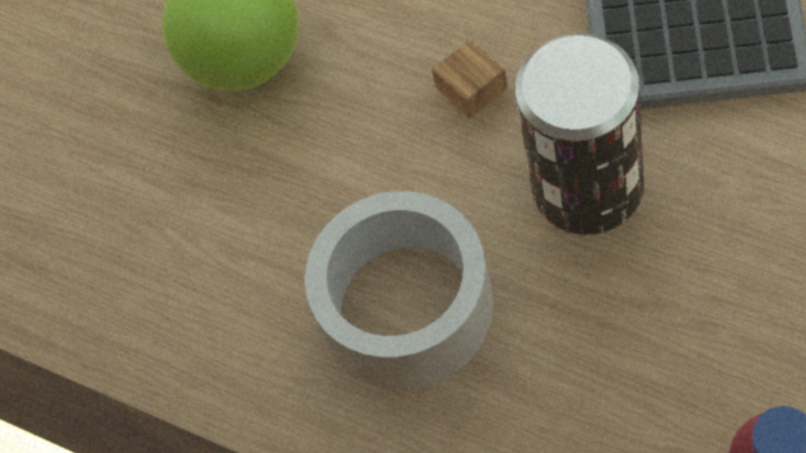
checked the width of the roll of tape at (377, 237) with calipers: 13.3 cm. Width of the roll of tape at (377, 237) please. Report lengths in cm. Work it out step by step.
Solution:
Physical size = 13.3 cm (from the question)
So the width is 13.3 cm.
